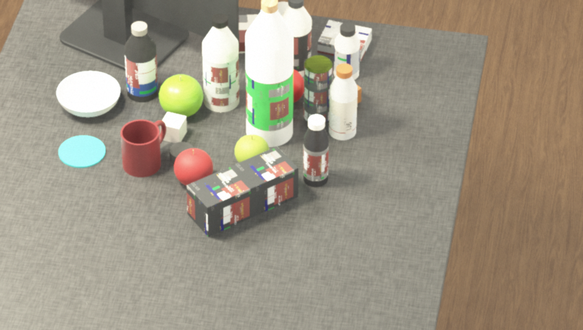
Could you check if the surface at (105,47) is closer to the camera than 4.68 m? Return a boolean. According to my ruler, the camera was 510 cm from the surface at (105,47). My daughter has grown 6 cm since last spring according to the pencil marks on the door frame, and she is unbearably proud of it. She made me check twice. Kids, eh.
False.
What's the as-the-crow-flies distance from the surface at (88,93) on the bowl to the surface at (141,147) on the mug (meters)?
About 0.33 m.
